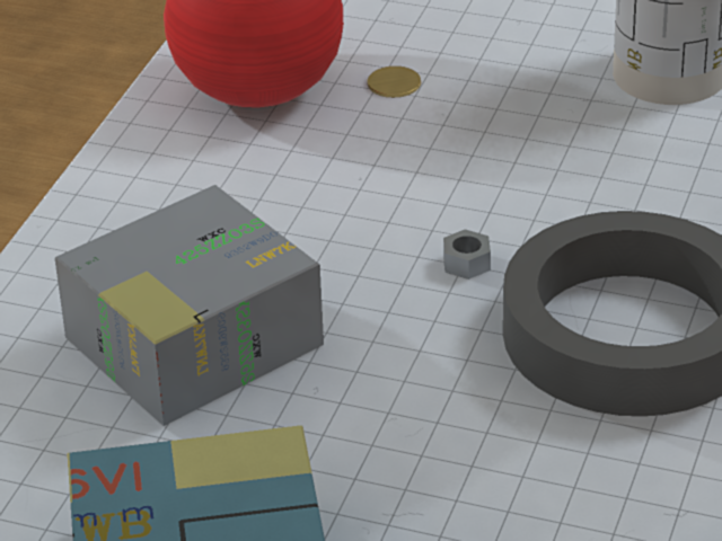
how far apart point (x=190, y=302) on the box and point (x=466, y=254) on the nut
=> Around 134 millimeters, point to point.
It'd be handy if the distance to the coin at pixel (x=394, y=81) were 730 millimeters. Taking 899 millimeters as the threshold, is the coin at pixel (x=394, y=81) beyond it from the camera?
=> yes
